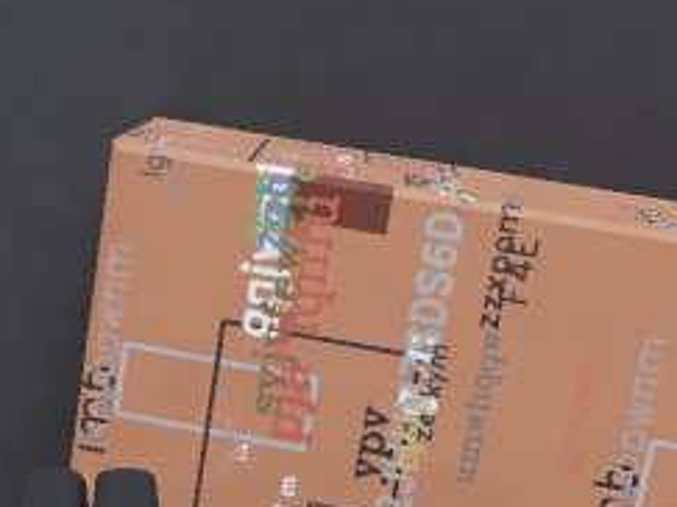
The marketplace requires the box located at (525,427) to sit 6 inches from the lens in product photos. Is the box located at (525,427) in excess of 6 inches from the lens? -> No.
